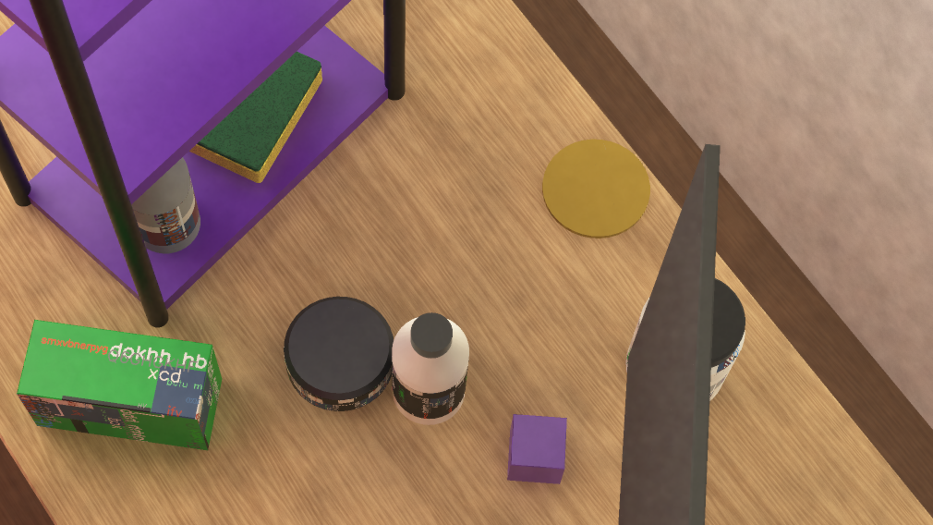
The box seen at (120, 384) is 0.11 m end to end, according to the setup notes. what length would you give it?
0.11 m
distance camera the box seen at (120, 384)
about 0.95 m
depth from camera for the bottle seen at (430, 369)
about 0.93 m
